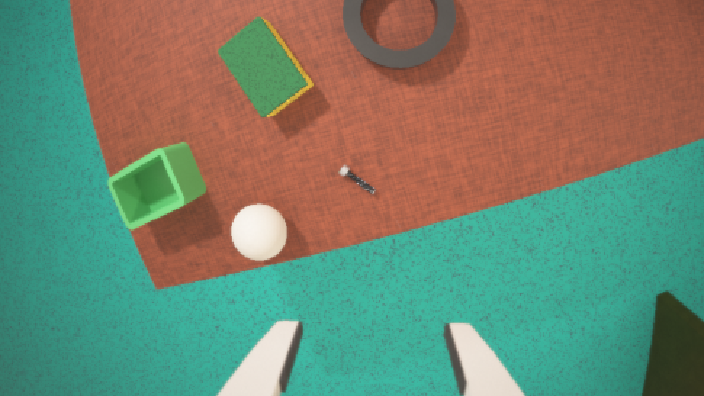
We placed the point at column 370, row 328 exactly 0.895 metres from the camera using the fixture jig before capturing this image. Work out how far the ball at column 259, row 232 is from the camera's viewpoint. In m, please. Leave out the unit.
0.259
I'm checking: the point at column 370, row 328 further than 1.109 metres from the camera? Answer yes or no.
no
